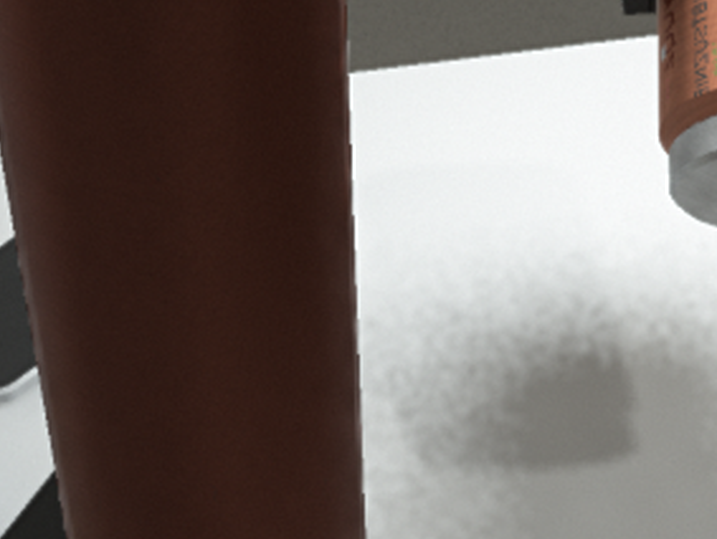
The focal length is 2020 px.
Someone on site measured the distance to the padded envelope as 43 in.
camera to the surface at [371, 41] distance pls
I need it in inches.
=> Approximately 84.9 in
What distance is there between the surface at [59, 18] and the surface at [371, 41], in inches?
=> Approximately 72.6 in
